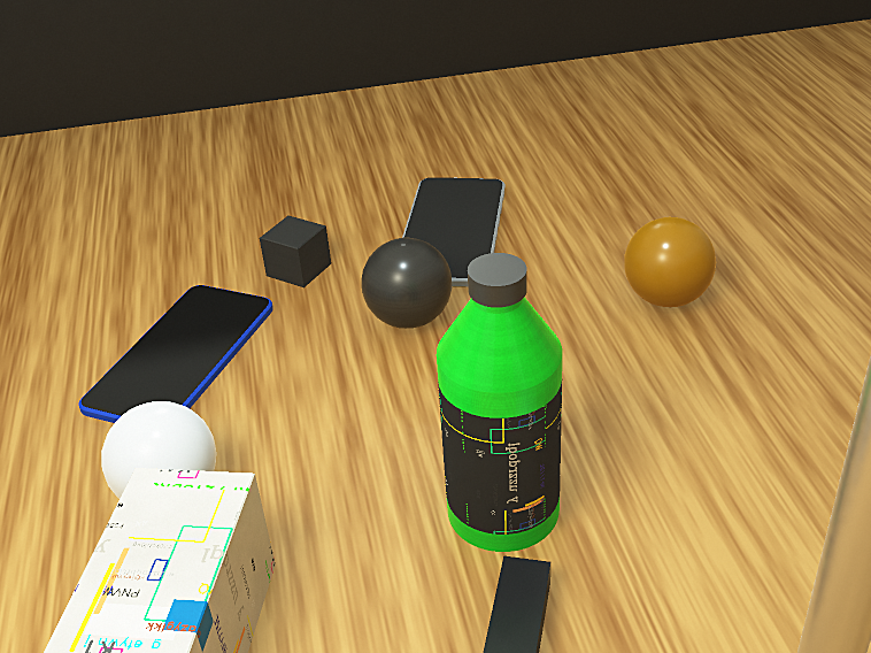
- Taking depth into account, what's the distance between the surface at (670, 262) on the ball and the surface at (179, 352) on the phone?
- Approximately 36 cm
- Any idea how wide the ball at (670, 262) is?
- Approximately 6 cm
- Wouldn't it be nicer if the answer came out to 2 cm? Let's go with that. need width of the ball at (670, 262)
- Approximately 6 cm
